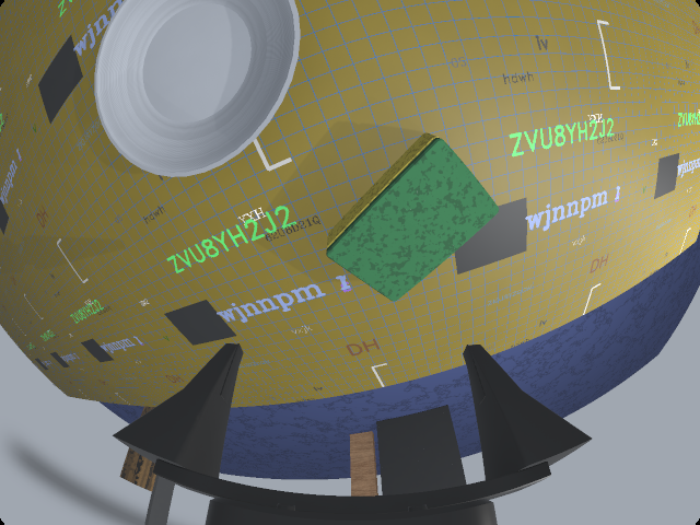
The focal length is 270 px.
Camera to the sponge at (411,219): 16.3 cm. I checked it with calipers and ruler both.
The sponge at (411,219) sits 16.3 cm from the camera.
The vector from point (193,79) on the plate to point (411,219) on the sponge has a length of 17.4 cm.
